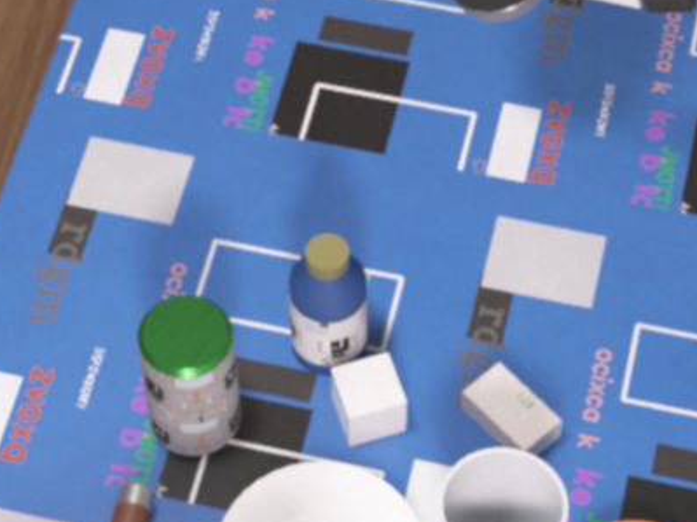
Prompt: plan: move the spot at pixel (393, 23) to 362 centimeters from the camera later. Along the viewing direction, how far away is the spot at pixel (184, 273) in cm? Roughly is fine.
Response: 179

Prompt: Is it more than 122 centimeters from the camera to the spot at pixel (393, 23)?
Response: Yes.

